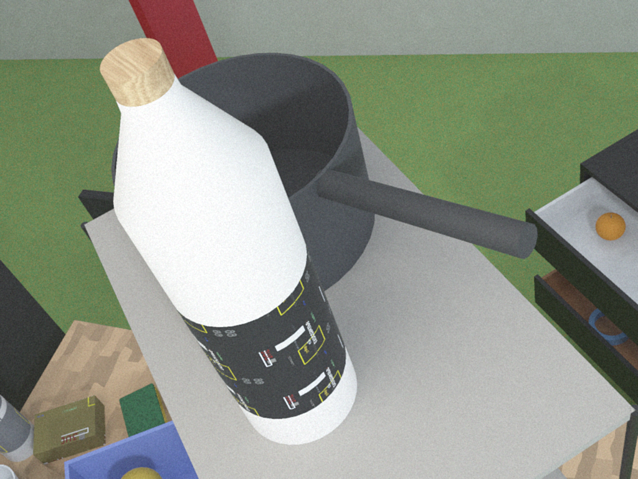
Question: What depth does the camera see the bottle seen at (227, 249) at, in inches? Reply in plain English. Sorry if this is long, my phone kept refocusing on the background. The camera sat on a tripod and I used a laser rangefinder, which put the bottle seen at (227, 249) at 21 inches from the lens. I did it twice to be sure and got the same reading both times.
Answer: It's 21 inches.

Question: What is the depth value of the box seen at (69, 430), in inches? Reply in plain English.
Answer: 77.3 inches from the camera.

